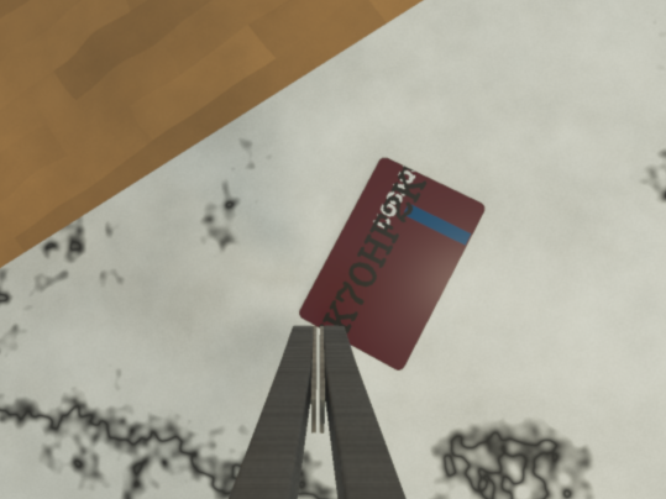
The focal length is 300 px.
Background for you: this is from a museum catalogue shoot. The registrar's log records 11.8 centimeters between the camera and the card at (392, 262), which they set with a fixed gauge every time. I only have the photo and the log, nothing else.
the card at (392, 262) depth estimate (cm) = 11.8
